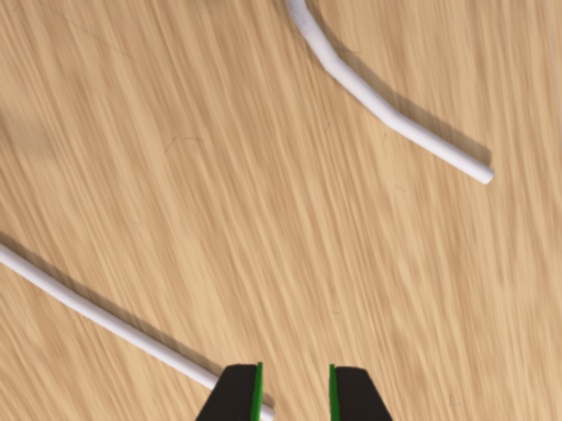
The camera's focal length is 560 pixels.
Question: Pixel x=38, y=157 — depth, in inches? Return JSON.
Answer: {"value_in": 6.1}

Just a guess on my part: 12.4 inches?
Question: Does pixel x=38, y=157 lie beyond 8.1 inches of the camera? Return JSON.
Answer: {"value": false}

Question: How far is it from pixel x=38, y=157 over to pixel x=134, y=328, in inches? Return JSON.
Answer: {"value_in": 2.3}

